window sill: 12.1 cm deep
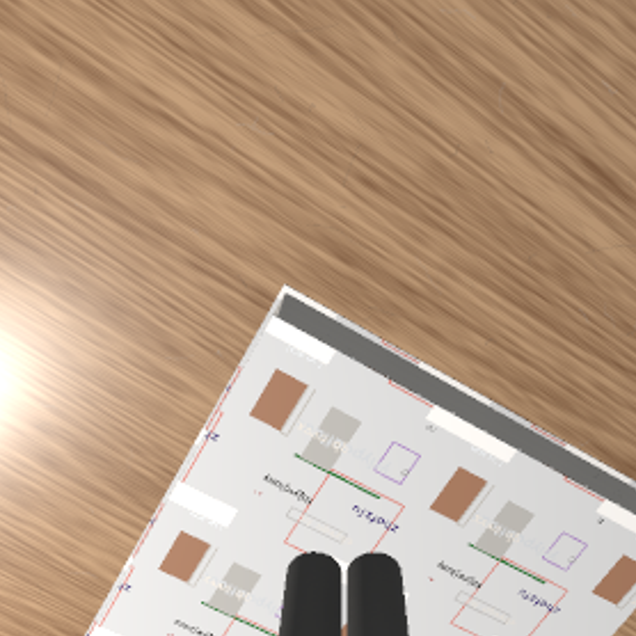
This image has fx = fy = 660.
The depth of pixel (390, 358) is 19.8 cm.
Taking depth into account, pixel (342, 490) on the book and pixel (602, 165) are 11.9 cm apart.
